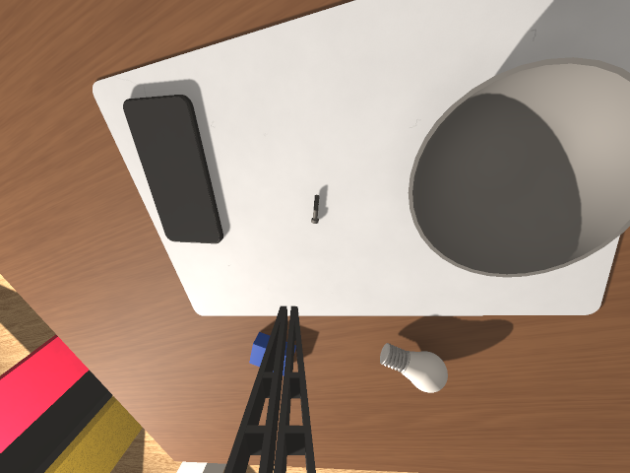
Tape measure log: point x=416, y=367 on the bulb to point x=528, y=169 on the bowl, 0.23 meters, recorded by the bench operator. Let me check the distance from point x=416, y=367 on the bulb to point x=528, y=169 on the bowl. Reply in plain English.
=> Using the given value, 0.23 meters.
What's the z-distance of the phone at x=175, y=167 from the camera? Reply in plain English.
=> The camera is 0.302 meters from the phone at x=175, y=167.
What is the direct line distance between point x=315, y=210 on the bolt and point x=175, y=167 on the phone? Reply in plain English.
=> Straight line: 0.156 meters.
